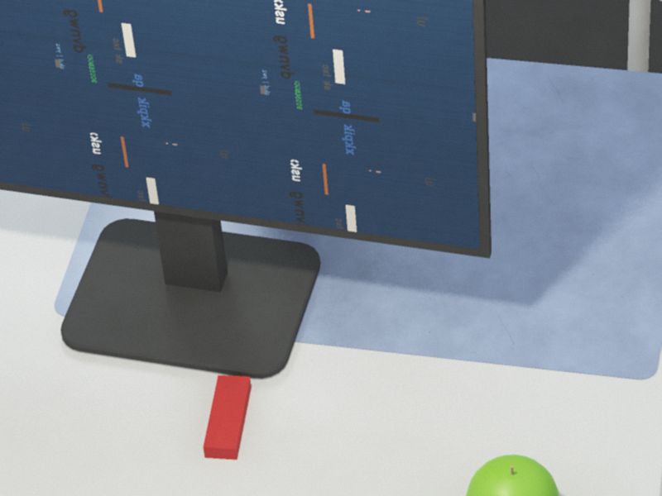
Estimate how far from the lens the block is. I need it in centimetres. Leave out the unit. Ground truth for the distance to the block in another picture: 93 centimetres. 235
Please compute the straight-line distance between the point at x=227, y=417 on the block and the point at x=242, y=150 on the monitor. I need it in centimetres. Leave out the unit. 24
